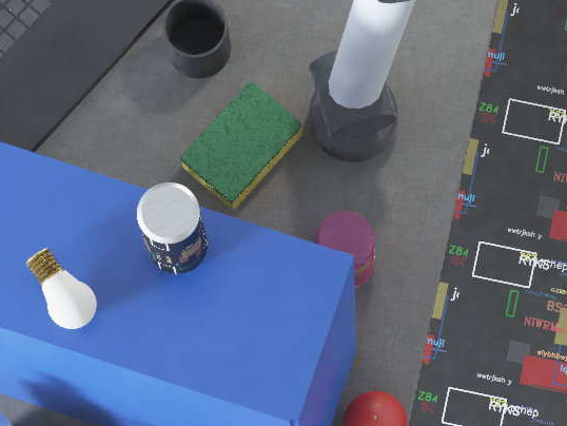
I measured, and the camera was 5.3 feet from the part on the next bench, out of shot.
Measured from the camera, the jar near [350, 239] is 9.7 feet away.
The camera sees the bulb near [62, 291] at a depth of 8.4 feet.
